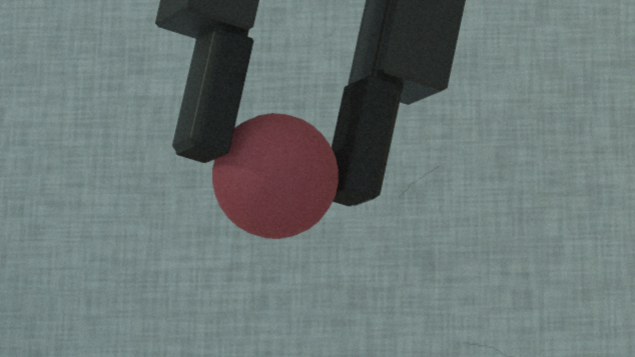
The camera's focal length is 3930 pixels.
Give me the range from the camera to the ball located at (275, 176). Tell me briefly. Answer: Approximately 1.097 metres.
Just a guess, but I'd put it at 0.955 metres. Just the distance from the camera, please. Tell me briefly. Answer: 1.097 metres or so.
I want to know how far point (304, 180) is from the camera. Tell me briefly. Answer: Estimated at 1.099 metres.
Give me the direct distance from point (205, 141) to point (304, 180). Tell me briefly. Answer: Roughly 0.03 metres in a straight line.
